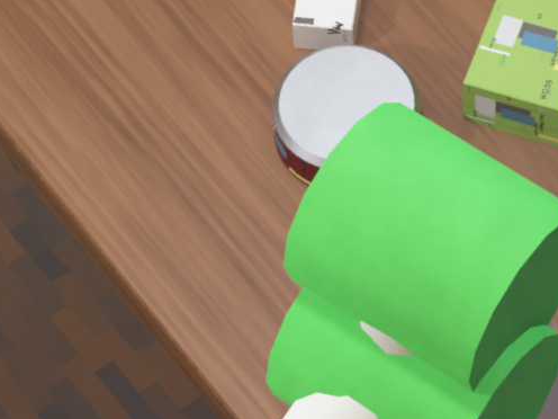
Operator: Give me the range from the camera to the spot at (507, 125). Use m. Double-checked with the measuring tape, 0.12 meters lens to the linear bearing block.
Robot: 1.89 meters
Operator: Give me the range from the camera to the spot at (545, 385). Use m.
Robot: 1.43 meters
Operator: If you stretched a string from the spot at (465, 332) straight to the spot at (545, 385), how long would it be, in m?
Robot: 0.1 meters
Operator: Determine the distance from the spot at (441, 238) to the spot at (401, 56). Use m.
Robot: 0.6 meters
